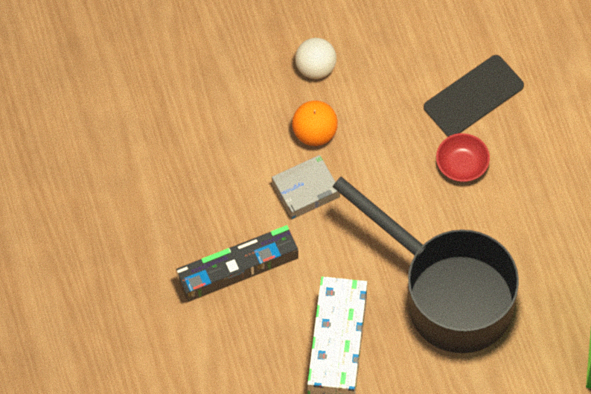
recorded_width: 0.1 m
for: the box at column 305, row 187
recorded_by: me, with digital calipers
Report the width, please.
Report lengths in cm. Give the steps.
True size ≈ 10.0 cm (your figure)
So the width is 10.0 cm.
